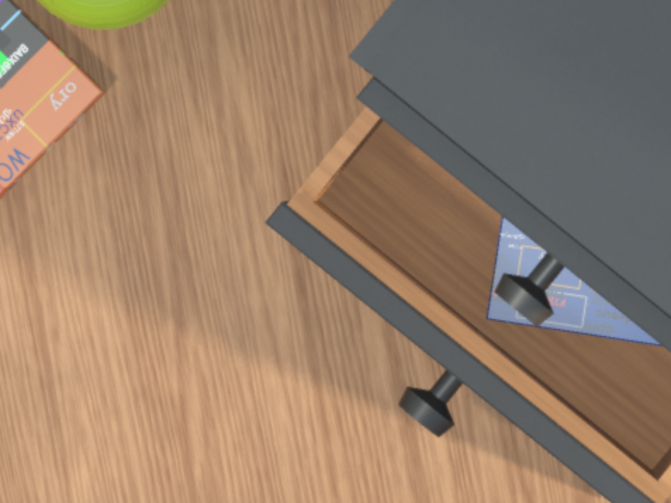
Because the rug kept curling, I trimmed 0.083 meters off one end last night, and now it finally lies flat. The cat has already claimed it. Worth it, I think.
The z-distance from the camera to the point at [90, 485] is 2.9 meters.
